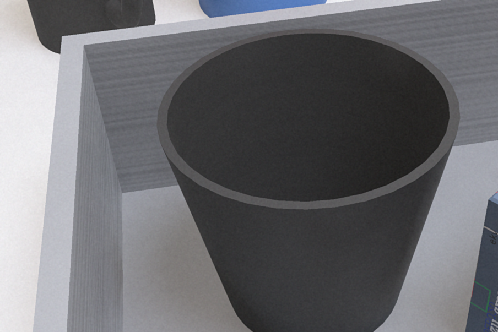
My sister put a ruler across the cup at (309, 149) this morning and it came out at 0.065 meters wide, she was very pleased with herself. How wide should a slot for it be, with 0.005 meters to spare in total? That would be 0.07 meters.
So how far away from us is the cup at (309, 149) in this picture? It's 0.222 meters away.
